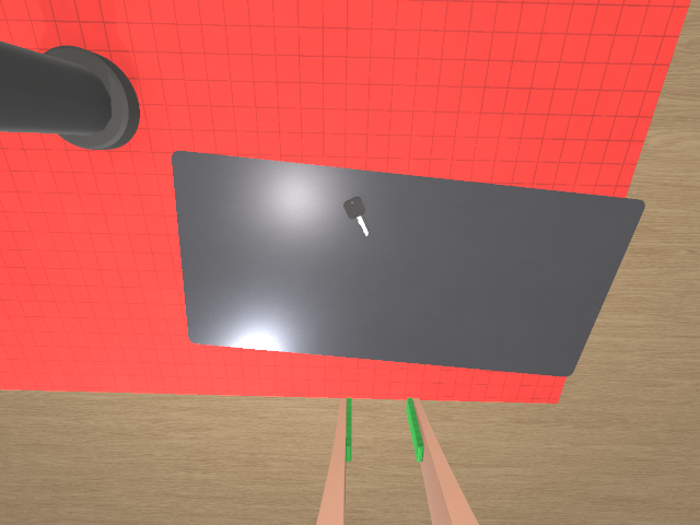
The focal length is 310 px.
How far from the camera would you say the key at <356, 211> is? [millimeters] 347
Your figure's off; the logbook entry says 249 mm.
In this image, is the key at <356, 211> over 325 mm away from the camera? Nope.
